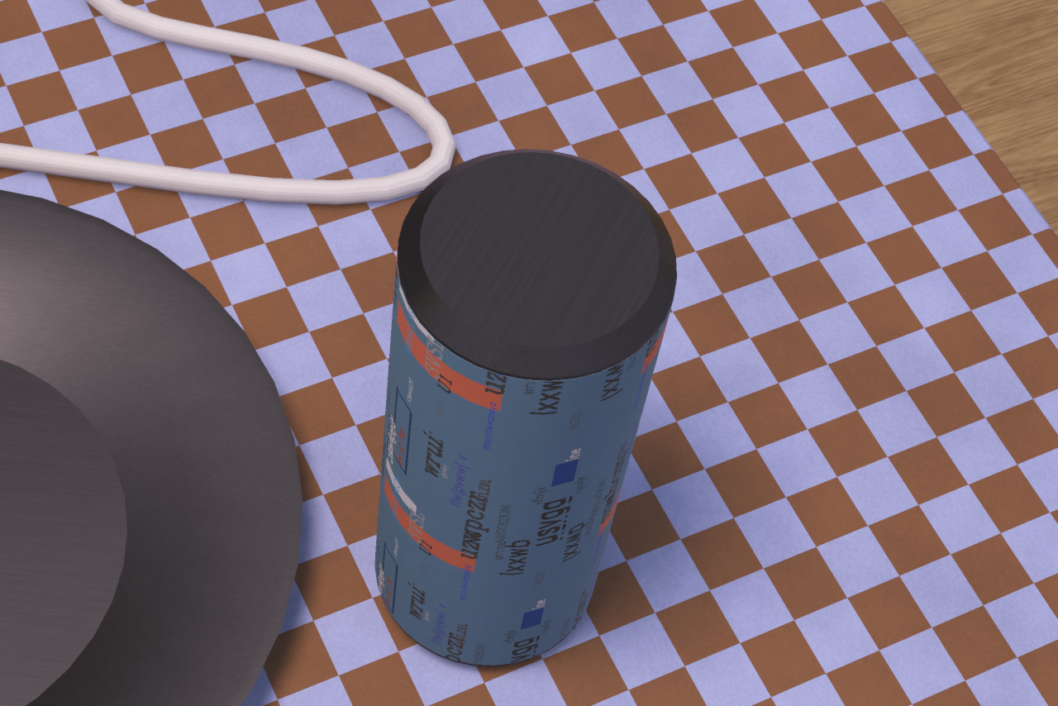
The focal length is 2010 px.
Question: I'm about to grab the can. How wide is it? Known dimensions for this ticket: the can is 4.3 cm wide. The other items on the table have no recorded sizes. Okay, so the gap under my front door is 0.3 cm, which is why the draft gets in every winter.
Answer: 4.3 cm.

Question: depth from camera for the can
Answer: 30.9 cm.

